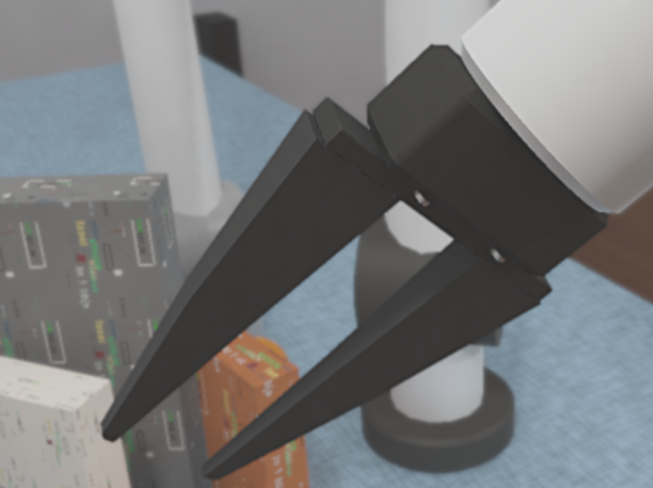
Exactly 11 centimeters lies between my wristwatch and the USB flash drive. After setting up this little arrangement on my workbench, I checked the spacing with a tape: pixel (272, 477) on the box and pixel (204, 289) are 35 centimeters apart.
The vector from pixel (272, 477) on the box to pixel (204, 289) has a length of 35 centimeters.
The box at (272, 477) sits 52 centimeters from the camera.
